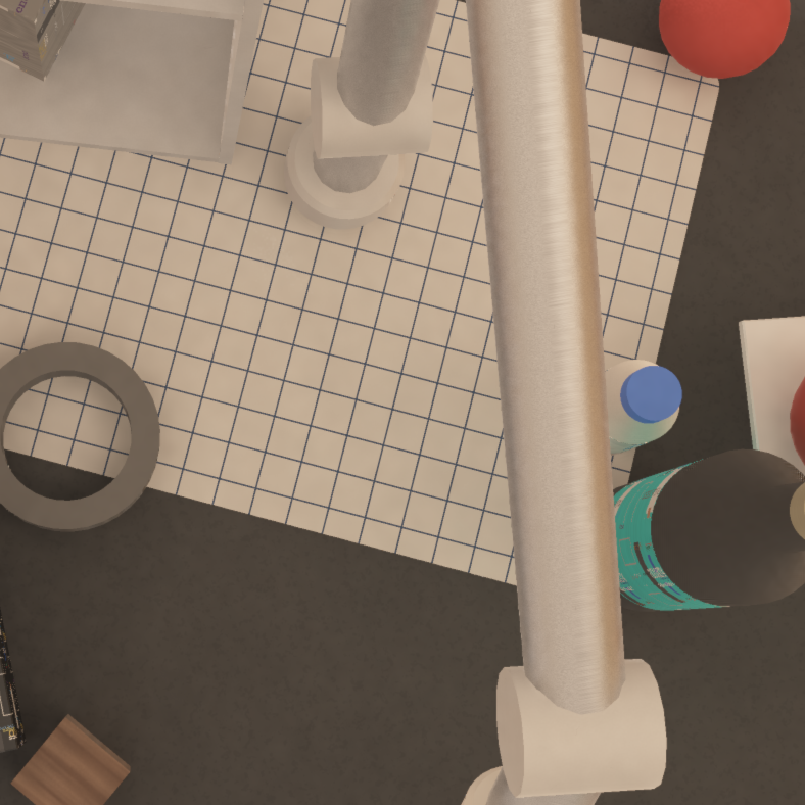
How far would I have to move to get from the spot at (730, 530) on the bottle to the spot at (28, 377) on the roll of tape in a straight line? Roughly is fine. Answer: ~41 cm.
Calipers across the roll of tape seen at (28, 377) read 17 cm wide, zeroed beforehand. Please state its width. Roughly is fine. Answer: 17 cm.
